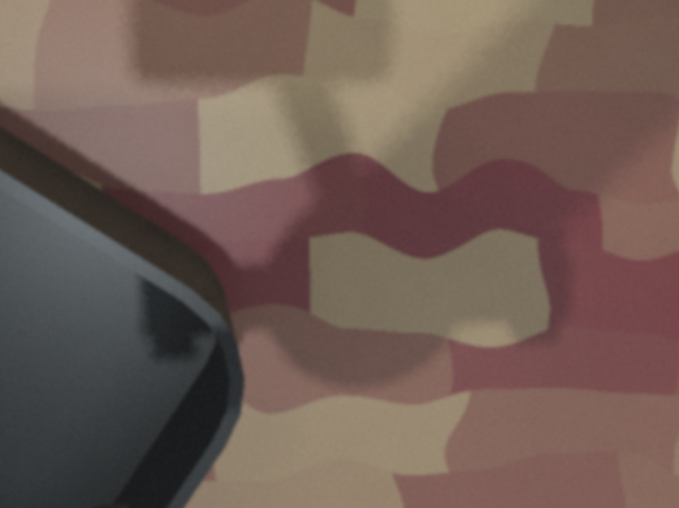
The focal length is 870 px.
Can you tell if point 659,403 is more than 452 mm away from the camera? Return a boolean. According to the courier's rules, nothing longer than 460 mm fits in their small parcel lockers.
false

